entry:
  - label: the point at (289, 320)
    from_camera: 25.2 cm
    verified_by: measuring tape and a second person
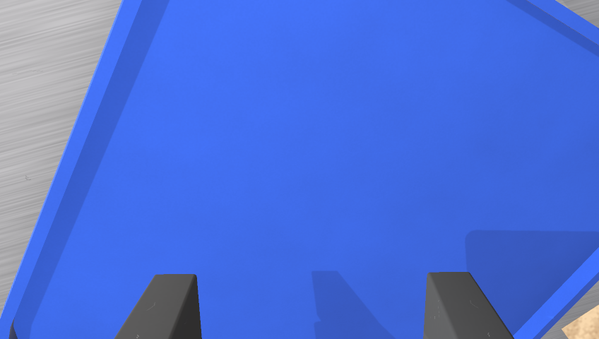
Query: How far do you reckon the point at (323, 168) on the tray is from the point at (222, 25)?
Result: Around 6.6 cm
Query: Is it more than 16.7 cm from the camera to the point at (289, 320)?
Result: Yep
